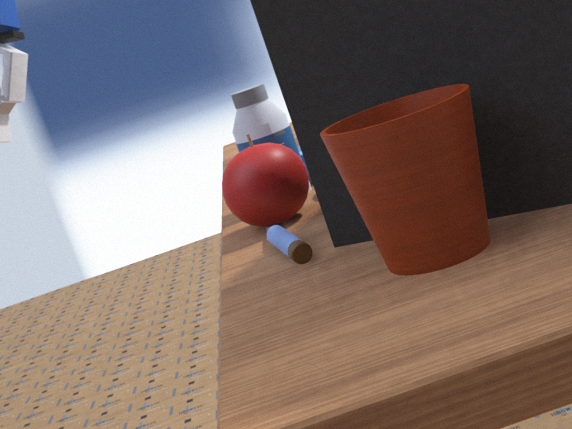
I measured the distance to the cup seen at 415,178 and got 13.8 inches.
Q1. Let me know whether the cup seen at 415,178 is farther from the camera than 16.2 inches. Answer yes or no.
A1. no

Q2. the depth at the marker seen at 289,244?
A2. 17.7 inches

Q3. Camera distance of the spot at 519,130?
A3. 15.4 inches

